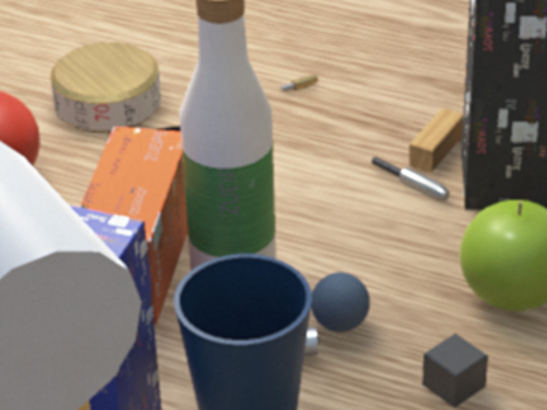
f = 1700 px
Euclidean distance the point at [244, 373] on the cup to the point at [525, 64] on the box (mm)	321
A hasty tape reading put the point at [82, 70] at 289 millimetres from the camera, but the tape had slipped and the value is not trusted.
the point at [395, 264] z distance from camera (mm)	1188
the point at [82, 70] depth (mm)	1331
